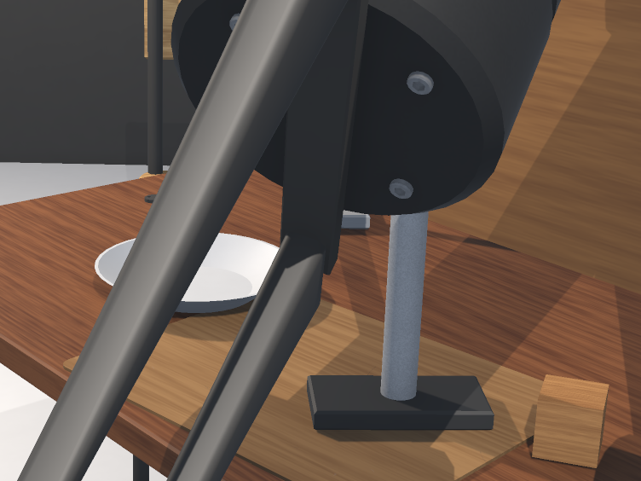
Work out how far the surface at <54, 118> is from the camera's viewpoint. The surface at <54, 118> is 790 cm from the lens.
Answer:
Depth: 790 cm.
